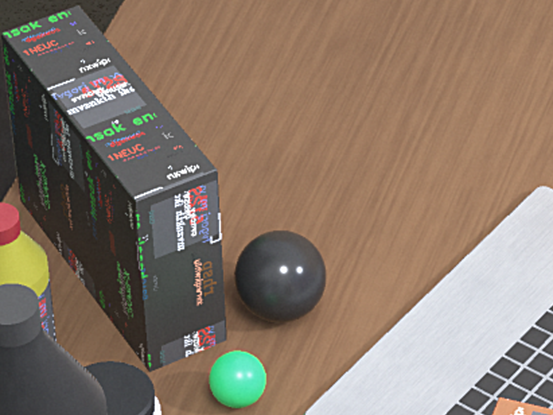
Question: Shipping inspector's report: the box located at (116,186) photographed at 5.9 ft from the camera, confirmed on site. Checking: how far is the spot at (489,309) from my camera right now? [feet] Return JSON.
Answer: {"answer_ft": 6.2}

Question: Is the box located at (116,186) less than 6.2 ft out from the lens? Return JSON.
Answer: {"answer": true}

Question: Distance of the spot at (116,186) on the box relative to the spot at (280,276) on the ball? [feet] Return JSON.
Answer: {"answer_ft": 0.4}

